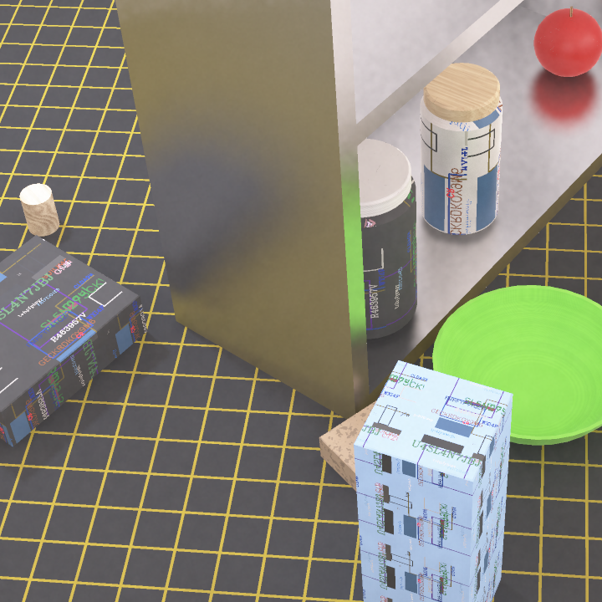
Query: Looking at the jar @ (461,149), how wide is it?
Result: 0.063 m
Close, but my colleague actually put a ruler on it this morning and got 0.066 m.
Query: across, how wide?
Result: 0.066 m
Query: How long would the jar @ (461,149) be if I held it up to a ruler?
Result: 0.15 m
